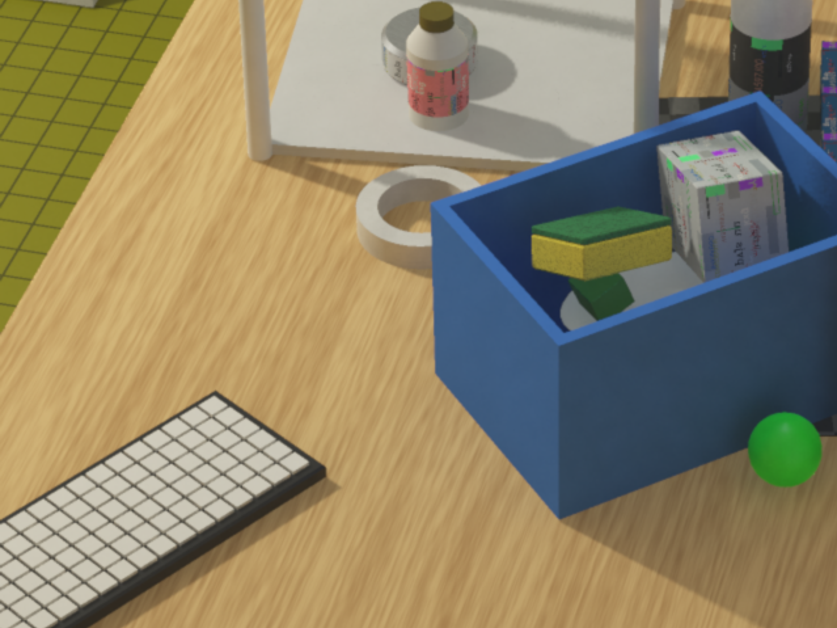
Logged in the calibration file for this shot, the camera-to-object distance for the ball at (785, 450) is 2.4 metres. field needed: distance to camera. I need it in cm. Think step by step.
Depth = 240.0 cm (as stated)
Answer: 240.0 cm
